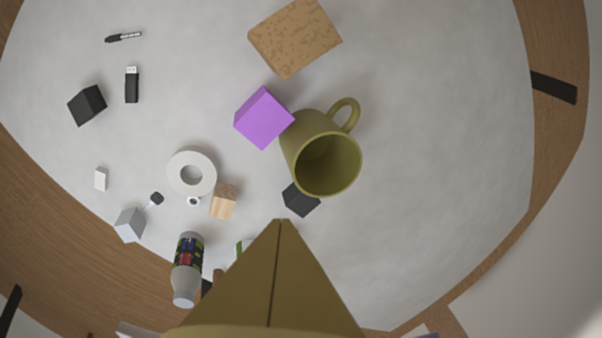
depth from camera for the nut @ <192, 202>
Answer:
327 mm
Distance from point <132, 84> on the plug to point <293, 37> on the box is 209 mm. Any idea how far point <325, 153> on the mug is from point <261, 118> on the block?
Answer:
125 mm
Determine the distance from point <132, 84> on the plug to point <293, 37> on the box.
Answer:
209 mm
